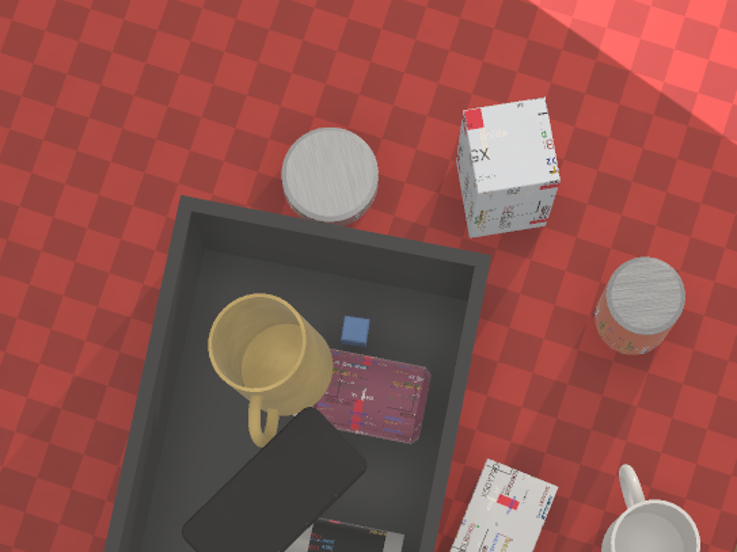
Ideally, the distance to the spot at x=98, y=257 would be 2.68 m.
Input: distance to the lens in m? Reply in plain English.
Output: The depth of the spot at x=98, y=257 is 2.3 m.
